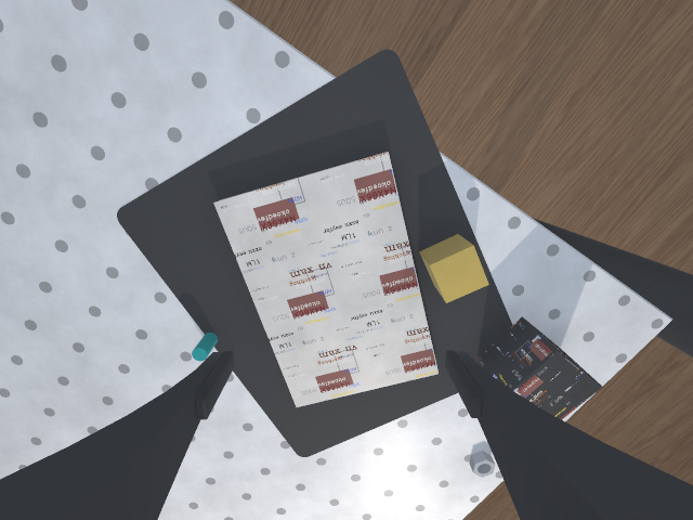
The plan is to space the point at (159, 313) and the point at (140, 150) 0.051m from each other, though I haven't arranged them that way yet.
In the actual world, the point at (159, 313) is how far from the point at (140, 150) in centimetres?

16.9 cm

